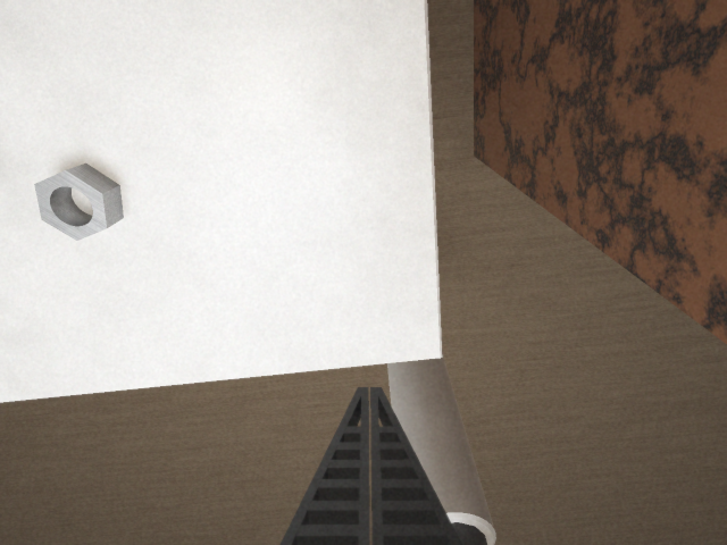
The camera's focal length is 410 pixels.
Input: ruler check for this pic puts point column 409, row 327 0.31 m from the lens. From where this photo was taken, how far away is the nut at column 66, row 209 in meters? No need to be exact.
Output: 0.26 m
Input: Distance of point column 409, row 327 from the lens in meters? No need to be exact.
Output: 0.31 m
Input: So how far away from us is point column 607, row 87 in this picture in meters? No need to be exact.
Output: 0.43 m
